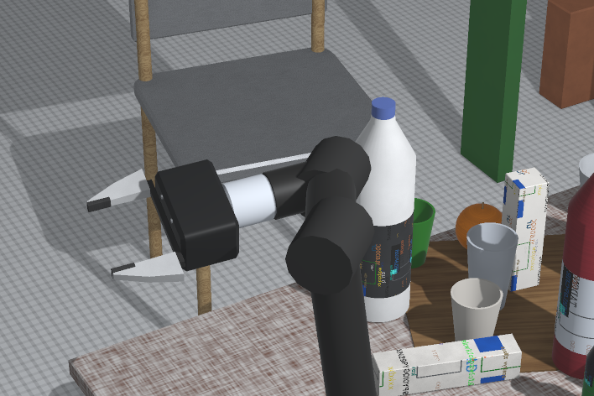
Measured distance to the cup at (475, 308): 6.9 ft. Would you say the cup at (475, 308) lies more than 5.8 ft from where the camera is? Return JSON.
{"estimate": true}
